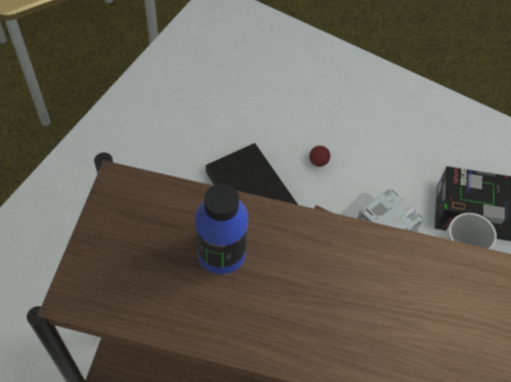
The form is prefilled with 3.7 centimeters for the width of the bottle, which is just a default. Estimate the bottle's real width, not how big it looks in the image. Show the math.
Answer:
Distance ~ 63.6 cm
Edge pixels: (196, 228), (246, 228)
Span in pixels = 246 - 196 = 50 px
Focal length ~ 720 px
Actual span = distance * span in pixels / focal length = 63.6 * 50 / 720 = 4.4 cm
